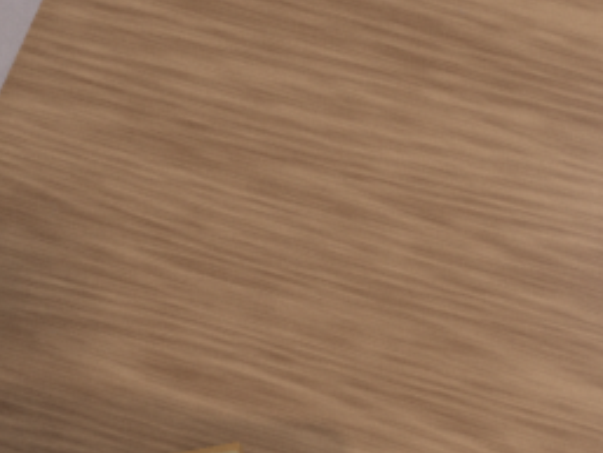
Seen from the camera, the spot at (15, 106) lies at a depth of 8.6 inches.
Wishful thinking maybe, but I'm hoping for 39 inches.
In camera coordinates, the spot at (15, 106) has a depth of 8.6 inches.
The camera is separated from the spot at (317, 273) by 8 inches.
